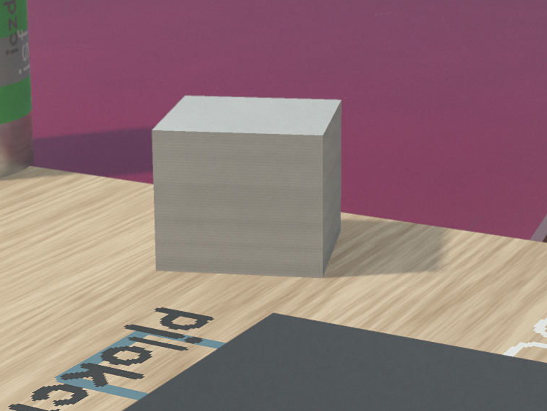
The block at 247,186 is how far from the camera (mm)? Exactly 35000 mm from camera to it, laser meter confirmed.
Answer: 35000 mm can't be right. It looks like about 349 mm.
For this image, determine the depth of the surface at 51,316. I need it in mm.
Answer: 330 mm
